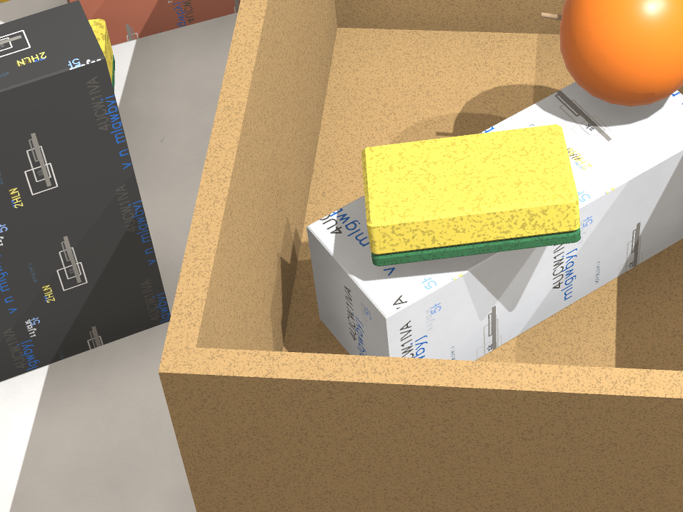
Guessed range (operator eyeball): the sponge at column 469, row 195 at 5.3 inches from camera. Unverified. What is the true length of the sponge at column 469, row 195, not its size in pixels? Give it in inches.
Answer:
3.8 inches
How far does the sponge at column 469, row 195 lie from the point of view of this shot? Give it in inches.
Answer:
31.3 inches
